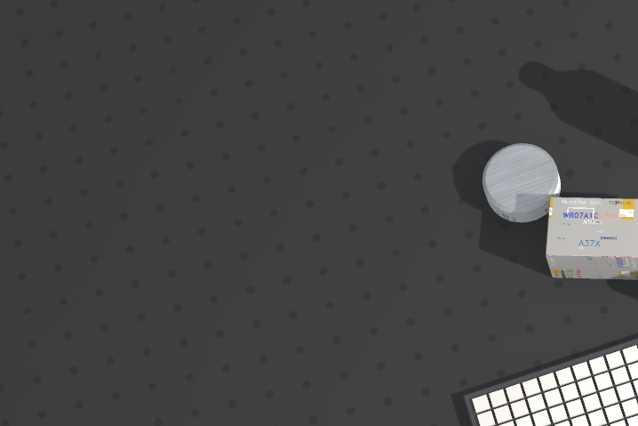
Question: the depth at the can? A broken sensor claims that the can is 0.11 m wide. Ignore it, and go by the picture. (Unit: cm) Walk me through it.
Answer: Real span ≈ 8.3 cm
Edges: (486, 194), (557, 171)
Span in the image = √((557 - 486)² + (194 - 171)²) = 75 px
Focal length ≈ 2310 px
Depth = focal length × real span / span in the image = 2310 × 8.3 / 75 = 255.6 cm
